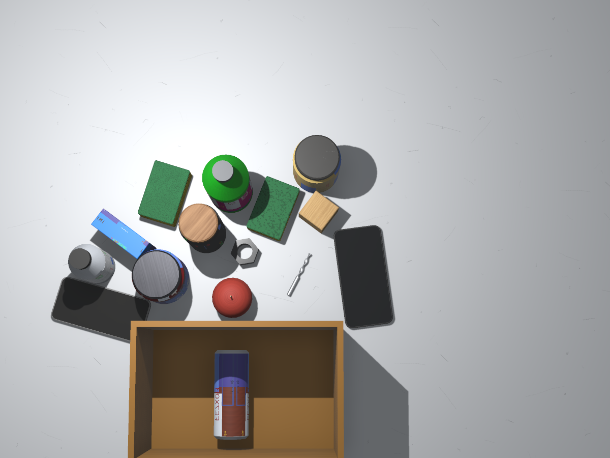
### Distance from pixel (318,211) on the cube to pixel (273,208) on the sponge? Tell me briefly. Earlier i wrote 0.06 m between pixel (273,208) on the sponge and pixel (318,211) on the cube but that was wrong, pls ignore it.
Straight line: 0.07 m.

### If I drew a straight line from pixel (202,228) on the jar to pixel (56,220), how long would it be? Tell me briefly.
Close to 0.29 m.

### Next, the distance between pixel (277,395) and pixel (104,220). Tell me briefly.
It comes to 0.38 m.

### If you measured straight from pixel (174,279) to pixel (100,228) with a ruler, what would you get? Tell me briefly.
I'd say 0.14 m.

